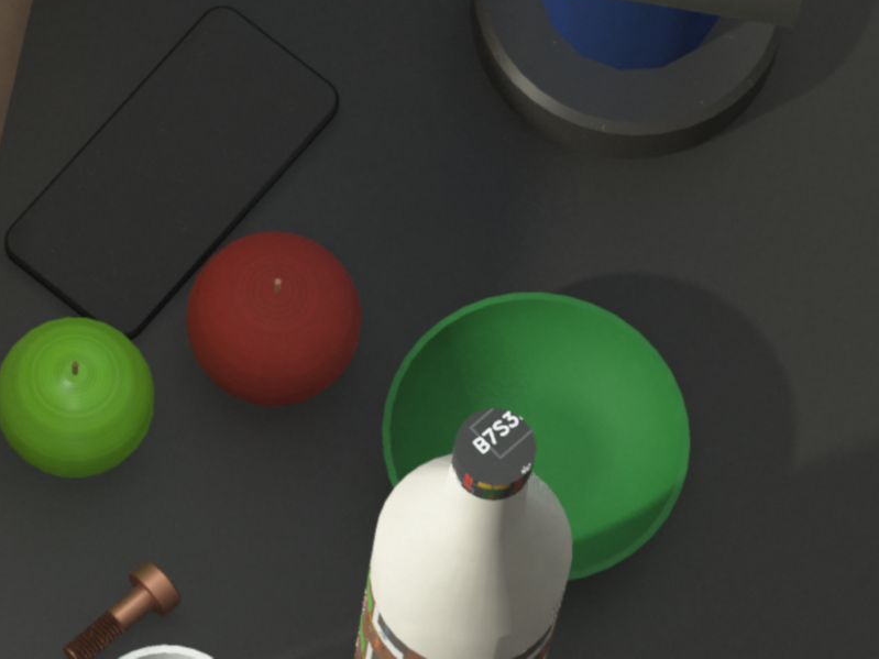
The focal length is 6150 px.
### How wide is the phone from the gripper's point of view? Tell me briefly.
roughly 0.07 m

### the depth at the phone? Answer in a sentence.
The depth is 2.61 m.

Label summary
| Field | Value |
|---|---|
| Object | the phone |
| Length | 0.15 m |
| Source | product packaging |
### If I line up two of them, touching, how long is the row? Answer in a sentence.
Going by the figure you gave, it's 0.3 m.

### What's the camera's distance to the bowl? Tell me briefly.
2.6 m.

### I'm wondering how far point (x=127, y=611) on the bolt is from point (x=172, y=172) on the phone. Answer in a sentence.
I get 0.2 m.

